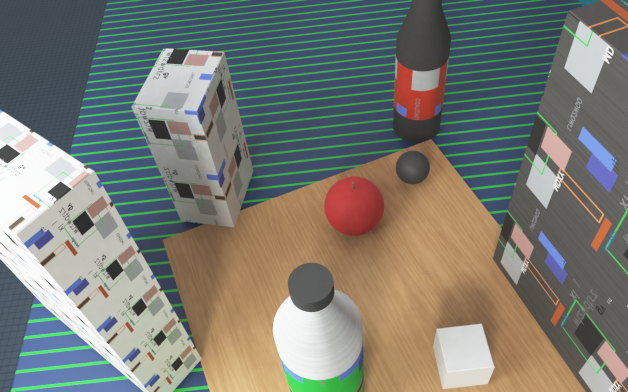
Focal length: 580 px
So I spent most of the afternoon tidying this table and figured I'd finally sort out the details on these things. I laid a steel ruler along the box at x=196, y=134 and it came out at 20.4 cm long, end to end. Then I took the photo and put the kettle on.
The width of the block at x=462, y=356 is 4.9 cm.
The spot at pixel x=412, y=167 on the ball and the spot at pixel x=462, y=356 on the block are 23.2 cm apart.
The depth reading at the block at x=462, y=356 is 51.9 cm.
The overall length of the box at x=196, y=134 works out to 20.4 cm.
